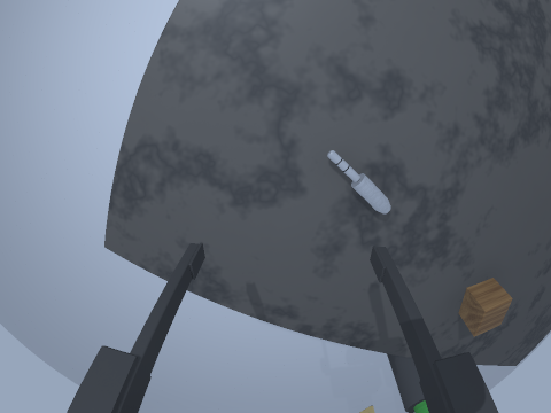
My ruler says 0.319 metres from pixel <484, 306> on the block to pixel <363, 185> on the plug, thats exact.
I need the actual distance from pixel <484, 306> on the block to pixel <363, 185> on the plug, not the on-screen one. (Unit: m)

The vector from pixel <484, 306> on the block to pixel <363, 185> on the plug has a length of 0.319 metres.

